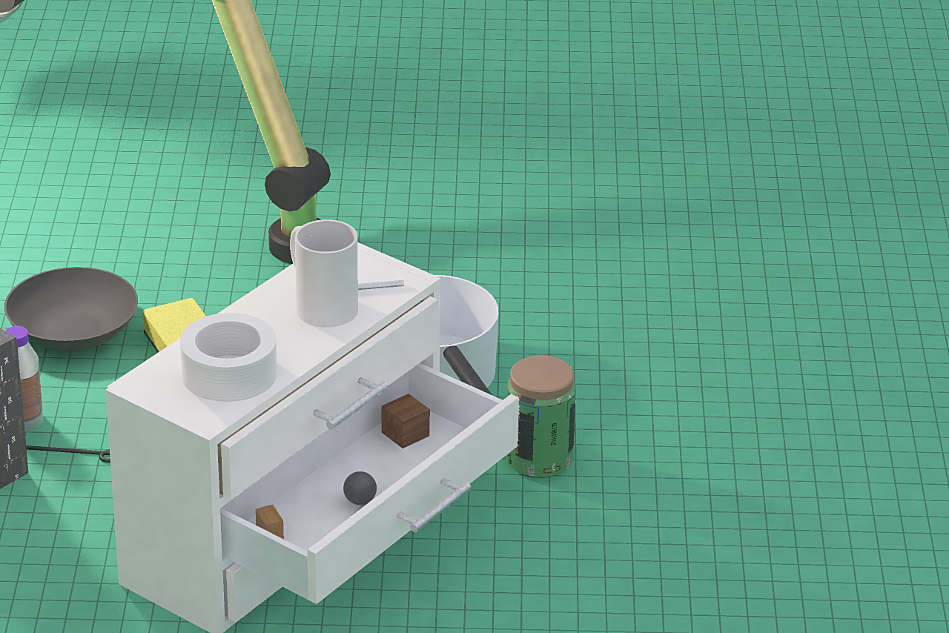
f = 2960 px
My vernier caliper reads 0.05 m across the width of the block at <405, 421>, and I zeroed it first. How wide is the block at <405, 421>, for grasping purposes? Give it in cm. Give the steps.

Real size = 5.0 cm (given)
No estimate is needed, so the answer is 5.0 cm.
